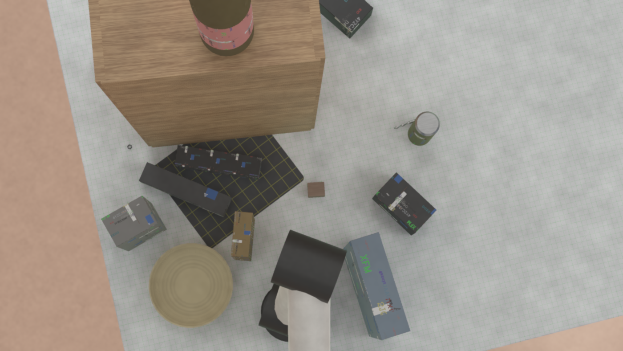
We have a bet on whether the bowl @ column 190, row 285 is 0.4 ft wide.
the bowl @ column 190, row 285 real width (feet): 0.6
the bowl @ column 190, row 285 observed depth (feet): 7.2
